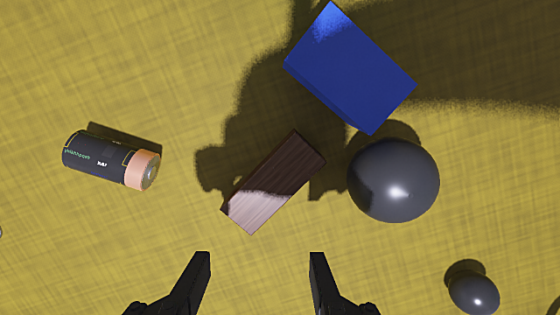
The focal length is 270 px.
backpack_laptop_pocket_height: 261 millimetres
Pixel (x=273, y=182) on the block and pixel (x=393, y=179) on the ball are 91 millimetres apart.
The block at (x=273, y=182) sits 220 millimetres from the camera.
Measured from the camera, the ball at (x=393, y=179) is 178 millimetres away.
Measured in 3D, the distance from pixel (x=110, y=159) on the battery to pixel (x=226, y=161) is 88 millimetres.
